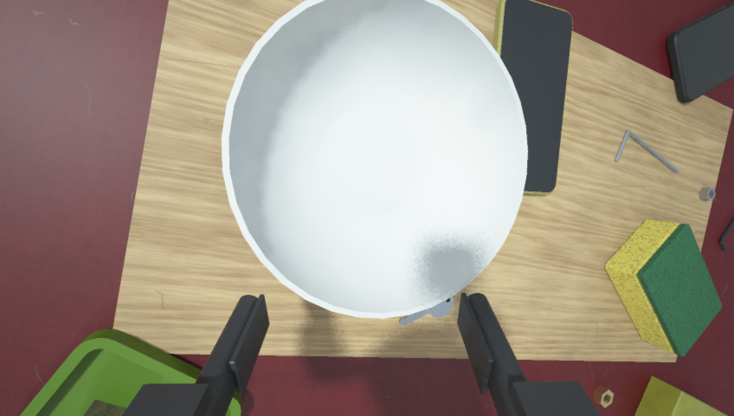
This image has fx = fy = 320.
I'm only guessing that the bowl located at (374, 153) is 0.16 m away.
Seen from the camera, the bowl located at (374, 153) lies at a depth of 0.22 m.
